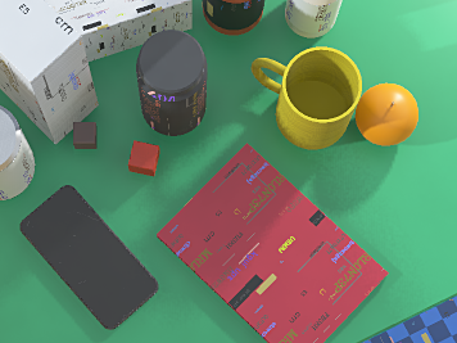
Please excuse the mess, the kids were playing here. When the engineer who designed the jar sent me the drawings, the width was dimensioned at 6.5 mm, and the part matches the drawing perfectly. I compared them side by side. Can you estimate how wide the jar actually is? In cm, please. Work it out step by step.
6.5 mm can't be right, so I'll go by the picture.
Depth ≈ 111.1 cm
Endpoints: (137, 82), (206, 82)
Apparent size = 206 - 137 = 69 px
Focal length ≈ 1170 px
Real size = depth * apparent size / focal length = 111.1 * 69 / 1170 = 6.6 cm
